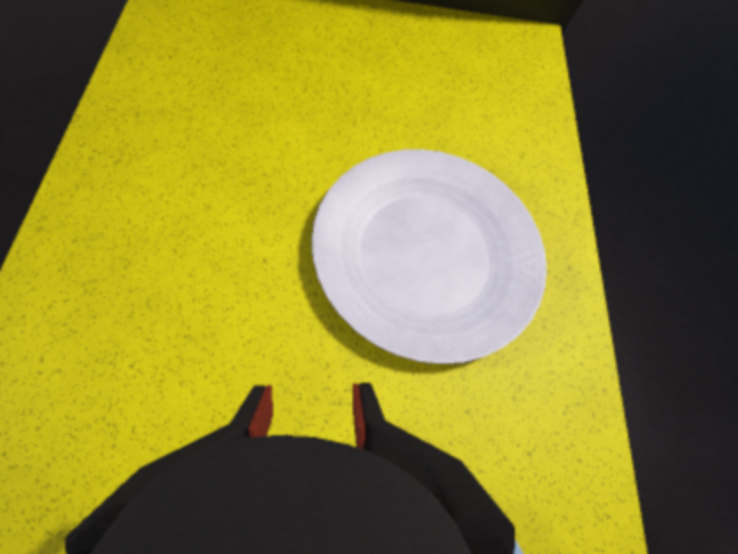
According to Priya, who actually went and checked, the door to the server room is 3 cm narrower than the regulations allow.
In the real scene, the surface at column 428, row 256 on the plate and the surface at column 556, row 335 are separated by 16 cm, point to point.
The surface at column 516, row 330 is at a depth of 42 cm.
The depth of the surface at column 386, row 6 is 62 cm.
